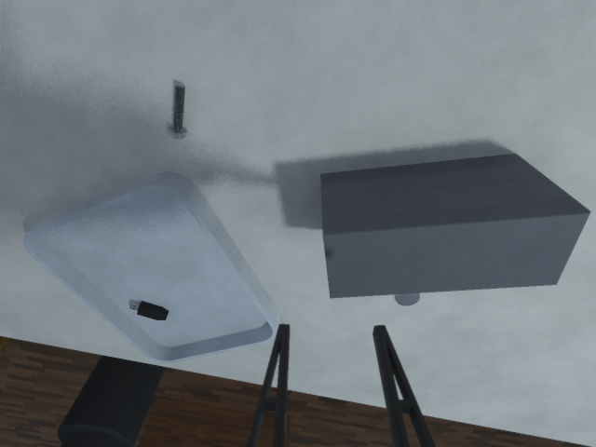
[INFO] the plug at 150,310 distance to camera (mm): 252
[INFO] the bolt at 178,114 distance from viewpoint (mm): 163
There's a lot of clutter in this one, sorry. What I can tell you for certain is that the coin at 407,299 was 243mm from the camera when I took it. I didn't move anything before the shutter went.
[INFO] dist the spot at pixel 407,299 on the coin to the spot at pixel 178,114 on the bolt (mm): 201
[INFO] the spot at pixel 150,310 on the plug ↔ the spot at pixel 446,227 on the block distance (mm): 225
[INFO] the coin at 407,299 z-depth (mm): 243
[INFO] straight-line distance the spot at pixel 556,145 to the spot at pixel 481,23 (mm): 80
